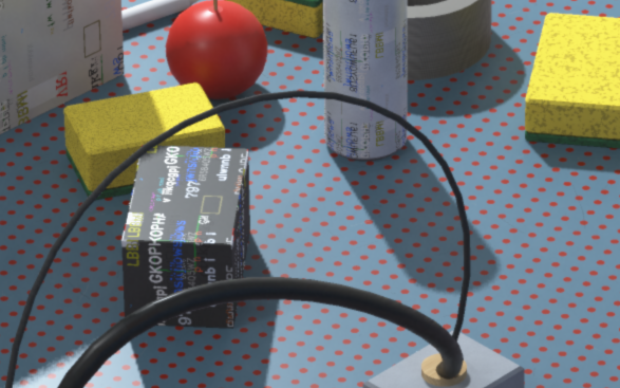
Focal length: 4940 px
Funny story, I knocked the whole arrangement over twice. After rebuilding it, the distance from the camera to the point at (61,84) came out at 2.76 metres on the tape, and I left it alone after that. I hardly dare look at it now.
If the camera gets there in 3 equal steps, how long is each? 0.92 metres
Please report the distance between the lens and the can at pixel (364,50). 2.67 metres
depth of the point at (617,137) 2.72 metres
